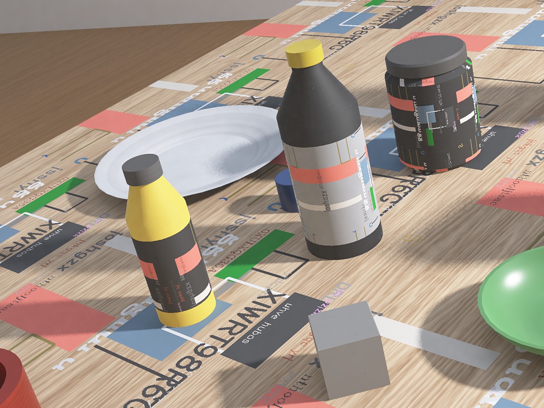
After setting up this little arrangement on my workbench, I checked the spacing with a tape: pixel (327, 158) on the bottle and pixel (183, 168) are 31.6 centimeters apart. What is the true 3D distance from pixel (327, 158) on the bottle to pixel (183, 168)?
31.6 centimeters
